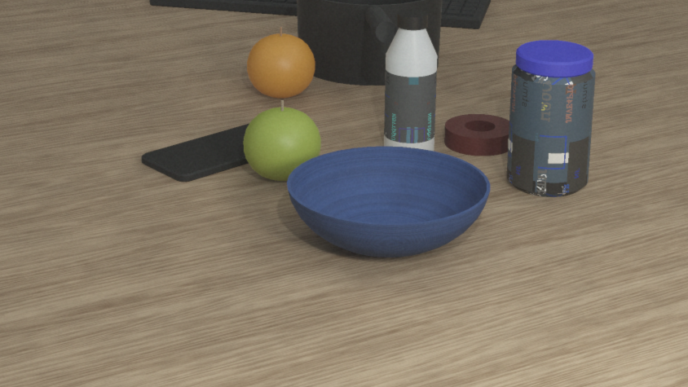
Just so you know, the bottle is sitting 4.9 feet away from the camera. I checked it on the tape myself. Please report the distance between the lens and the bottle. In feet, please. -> 4.9
